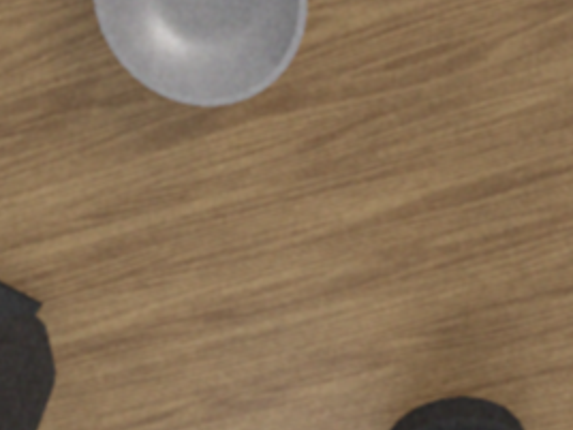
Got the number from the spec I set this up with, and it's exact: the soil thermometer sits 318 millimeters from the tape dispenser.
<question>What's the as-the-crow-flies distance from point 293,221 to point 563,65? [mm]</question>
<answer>144 millimeters</answer>
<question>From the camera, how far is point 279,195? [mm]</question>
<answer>358 millimeters</answer>
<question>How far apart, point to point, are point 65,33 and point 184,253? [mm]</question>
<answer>119 millimeters</answer>
